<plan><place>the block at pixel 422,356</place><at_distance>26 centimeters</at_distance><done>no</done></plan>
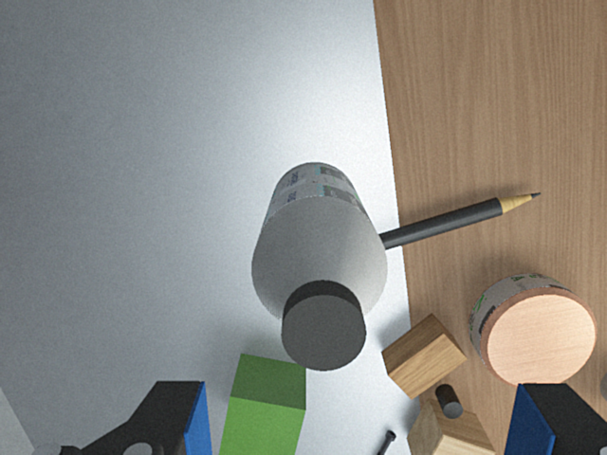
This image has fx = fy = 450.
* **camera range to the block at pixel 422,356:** 33.6 centimeters
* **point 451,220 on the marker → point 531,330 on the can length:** 9.9 centimeters
